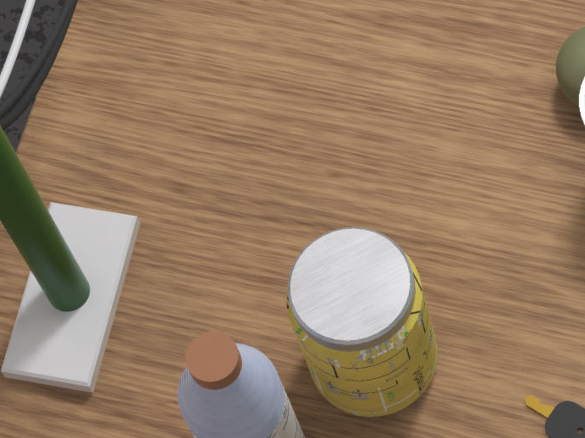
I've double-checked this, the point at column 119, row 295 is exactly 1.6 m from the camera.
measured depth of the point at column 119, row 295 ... 1.6 m.
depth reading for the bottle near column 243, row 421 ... 1.41 m.
